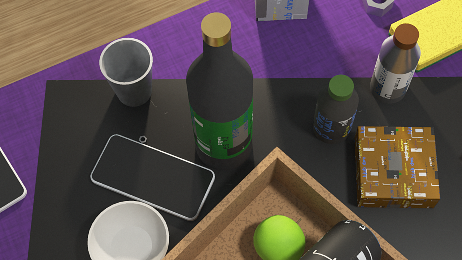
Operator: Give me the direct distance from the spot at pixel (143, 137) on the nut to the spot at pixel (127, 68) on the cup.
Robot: roughly 0.099 metres
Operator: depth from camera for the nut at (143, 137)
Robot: roughly 1.078 metres
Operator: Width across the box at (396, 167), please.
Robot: roughly 0.102 metres
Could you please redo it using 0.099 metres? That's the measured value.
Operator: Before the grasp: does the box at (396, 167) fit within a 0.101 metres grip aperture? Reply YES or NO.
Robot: YES
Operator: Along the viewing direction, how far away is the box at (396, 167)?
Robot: roughly 0.988 metres
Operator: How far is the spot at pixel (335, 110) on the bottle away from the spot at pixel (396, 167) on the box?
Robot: roughly 0.108 metres
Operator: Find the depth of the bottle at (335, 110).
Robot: roughly 0.962 metres
